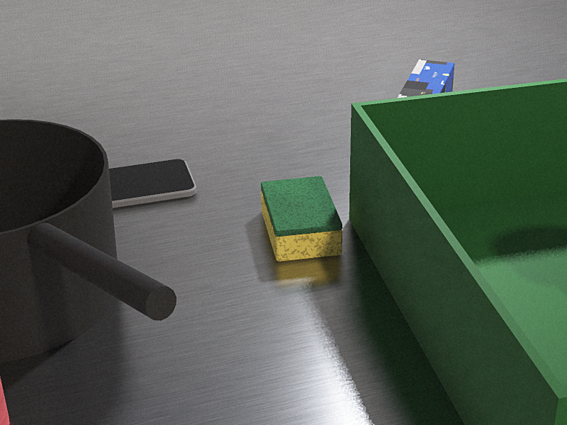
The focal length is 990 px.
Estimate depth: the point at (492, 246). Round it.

89 cm

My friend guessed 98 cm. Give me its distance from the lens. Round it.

89 cm

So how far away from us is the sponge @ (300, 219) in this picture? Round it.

87 cm

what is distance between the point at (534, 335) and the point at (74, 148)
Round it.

42 cm

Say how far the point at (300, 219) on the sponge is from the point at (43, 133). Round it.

24 cm

